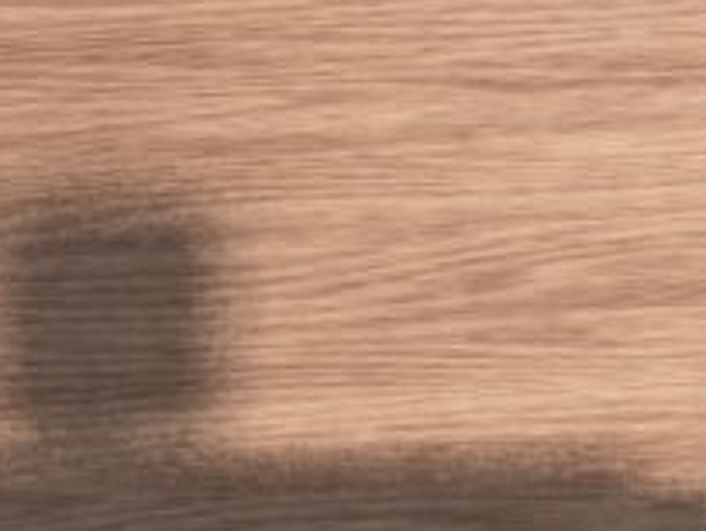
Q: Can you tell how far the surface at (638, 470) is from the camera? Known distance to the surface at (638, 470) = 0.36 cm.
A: 0.36 cm can't be right. It looks like about 32.9 cm.
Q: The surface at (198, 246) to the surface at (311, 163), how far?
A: Roughly 3.2 cm.
